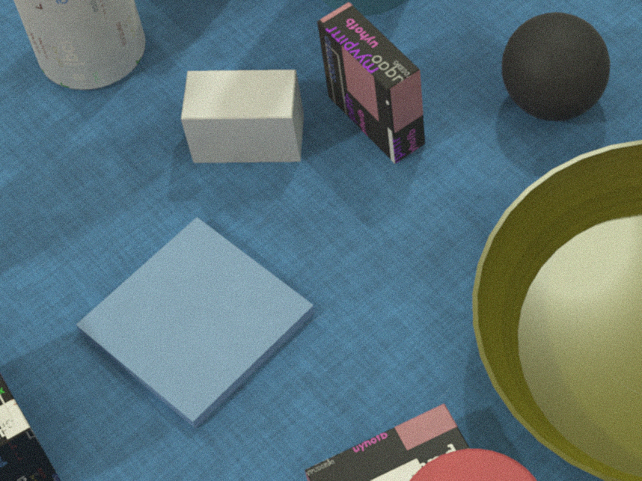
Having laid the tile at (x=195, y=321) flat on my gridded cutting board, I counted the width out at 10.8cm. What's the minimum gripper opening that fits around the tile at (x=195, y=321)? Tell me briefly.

10.8cm

